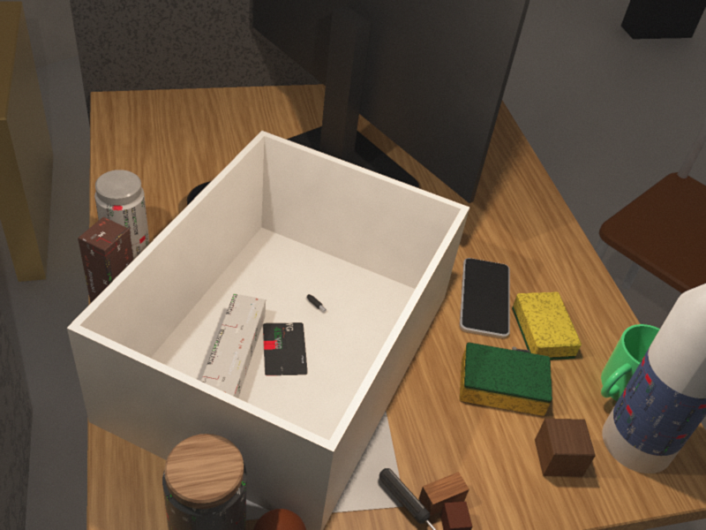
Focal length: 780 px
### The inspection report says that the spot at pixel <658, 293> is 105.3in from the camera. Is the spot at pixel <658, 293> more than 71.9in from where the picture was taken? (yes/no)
yes

